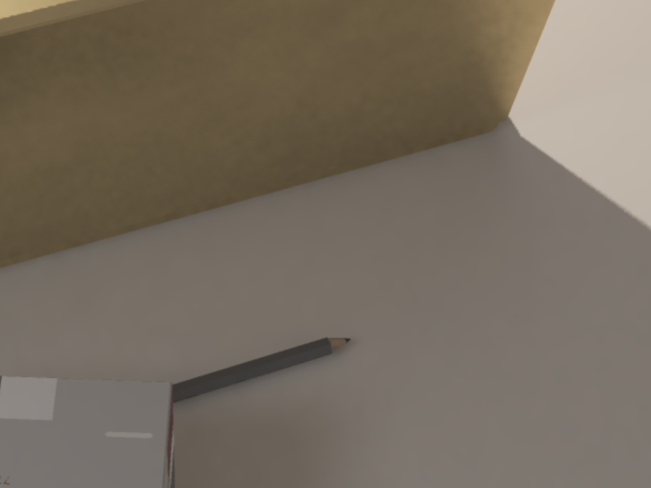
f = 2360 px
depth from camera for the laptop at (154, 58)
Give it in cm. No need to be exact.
95 cm
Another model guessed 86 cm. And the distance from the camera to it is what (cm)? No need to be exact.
95 cm
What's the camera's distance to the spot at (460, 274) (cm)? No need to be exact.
108 cm
